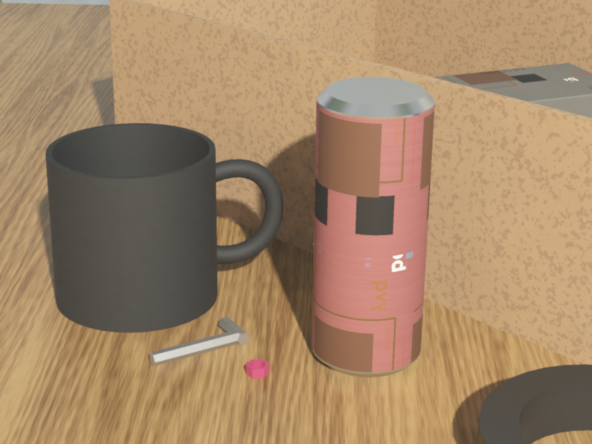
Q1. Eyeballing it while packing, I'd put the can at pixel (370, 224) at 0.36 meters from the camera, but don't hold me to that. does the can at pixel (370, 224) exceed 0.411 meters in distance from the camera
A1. yes

